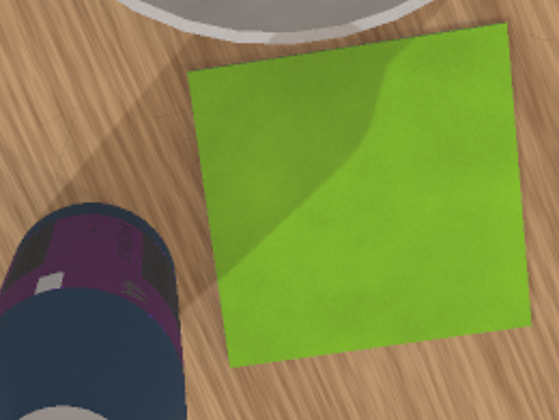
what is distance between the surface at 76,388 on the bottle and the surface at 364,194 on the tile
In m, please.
0.142 meters.
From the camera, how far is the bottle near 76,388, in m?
0.239 meters.
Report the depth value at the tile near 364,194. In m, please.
0.358 meters.
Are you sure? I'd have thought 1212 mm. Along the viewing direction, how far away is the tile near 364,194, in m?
0.358 meters.
